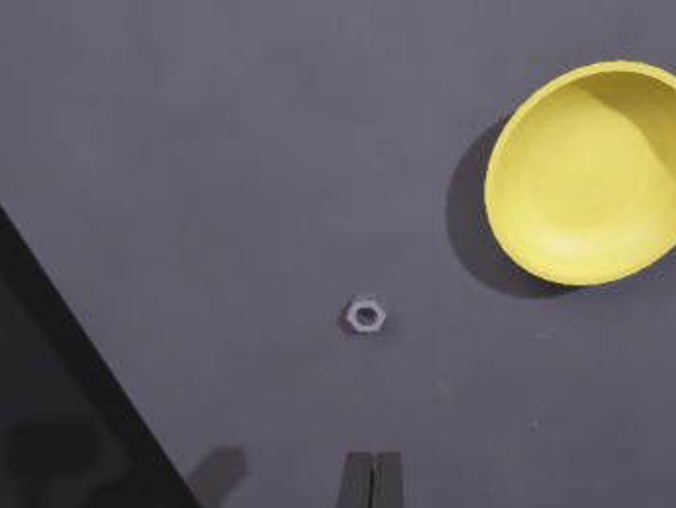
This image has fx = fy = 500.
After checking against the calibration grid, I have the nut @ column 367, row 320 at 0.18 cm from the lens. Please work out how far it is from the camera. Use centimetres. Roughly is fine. It looks closer to 24 cm, so I'd double-check that 0.18 cm.
